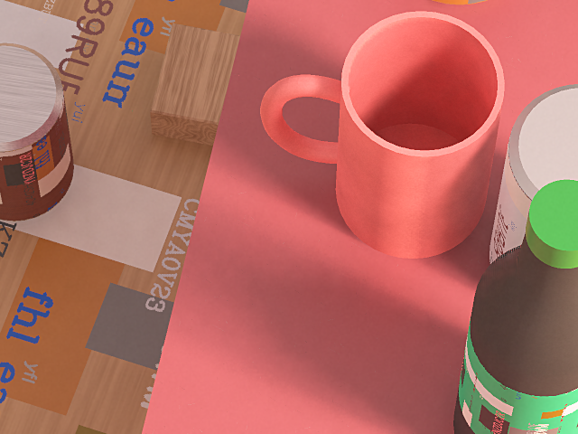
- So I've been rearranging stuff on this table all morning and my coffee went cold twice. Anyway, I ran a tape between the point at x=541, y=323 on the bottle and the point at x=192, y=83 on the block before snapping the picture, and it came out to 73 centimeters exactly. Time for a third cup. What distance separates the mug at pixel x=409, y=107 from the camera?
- 137.8 centimeters
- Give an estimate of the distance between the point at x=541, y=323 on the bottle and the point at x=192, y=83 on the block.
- 73 centimeters
